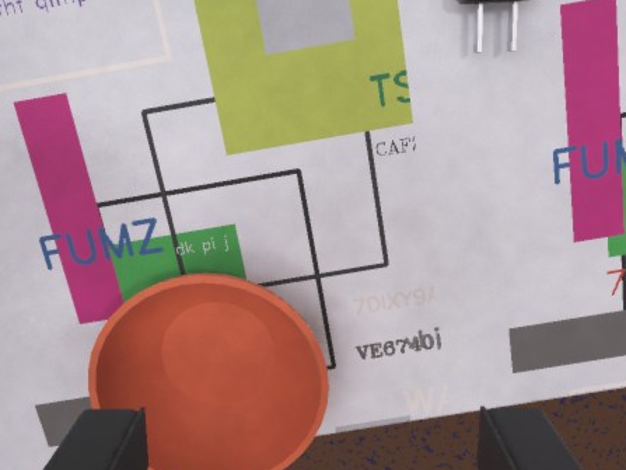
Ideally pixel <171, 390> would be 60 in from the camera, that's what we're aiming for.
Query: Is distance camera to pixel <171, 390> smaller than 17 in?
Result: Yep.
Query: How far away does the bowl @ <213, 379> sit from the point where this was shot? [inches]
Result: About 11.7 in.
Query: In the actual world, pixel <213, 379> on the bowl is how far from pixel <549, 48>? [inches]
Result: About 7.7 in.
